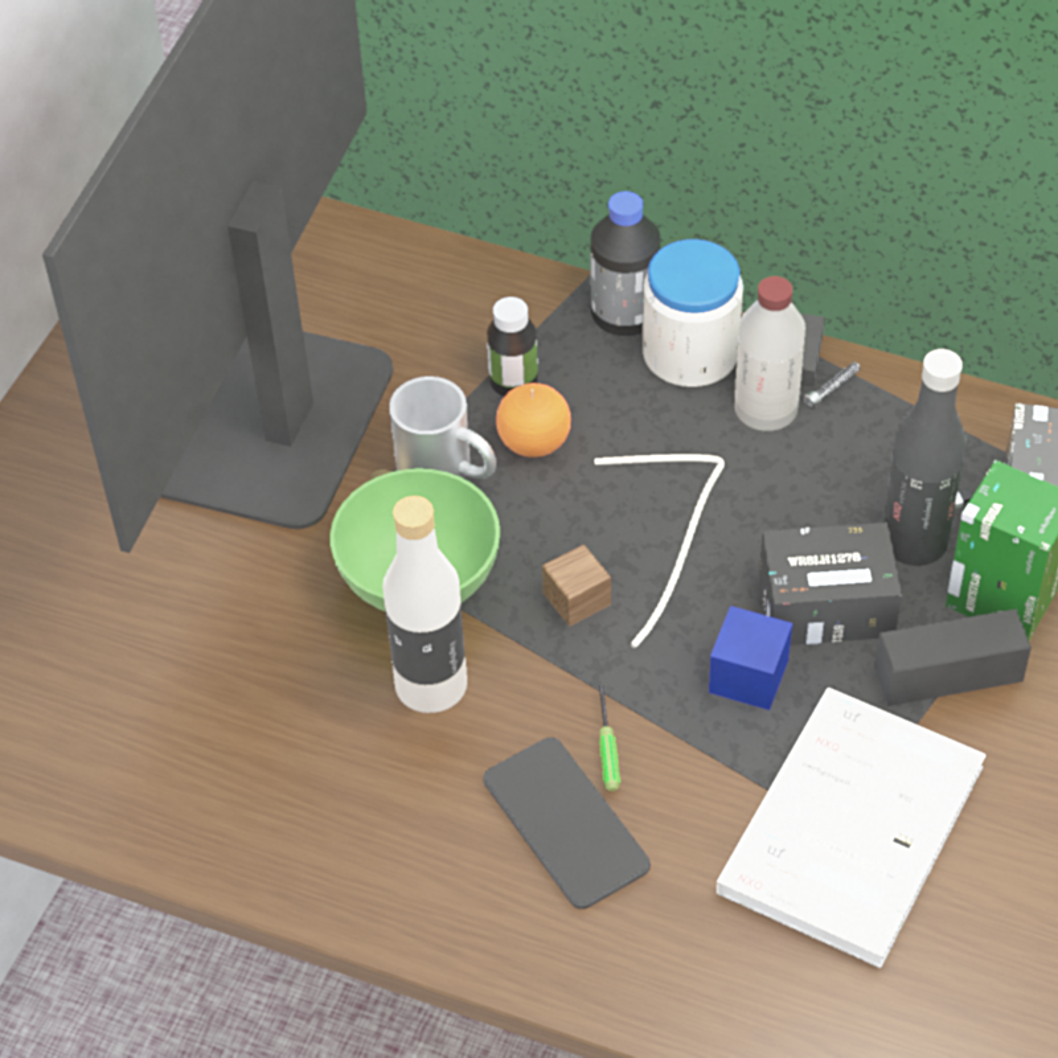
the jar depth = 2.14 m
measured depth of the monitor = 1.96 m
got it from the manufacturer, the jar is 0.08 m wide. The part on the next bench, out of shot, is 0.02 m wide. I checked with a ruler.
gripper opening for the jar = 0.08 m
